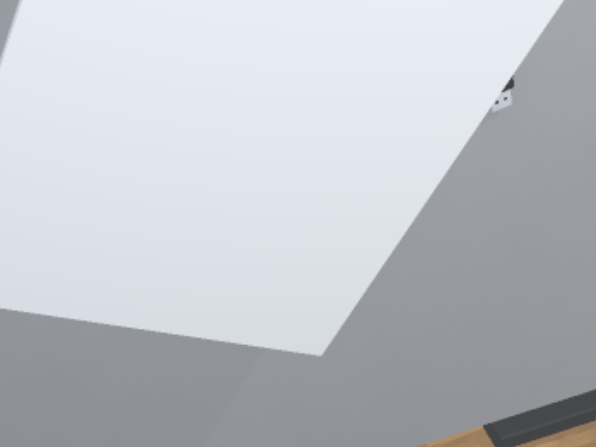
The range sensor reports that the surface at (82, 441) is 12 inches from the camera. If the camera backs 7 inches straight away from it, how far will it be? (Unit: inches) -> 19 inches
